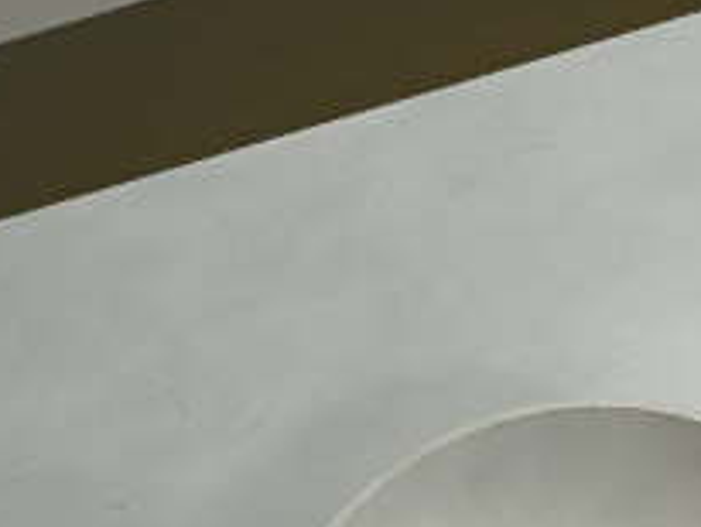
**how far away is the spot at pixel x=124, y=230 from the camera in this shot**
446 mm

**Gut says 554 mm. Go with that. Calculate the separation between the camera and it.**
446 mm

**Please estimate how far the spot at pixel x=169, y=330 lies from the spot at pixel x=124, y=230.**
110 mm

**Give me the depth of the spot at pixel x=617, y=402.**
194 mm

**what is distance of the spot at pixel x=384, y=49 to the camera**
2754 mm

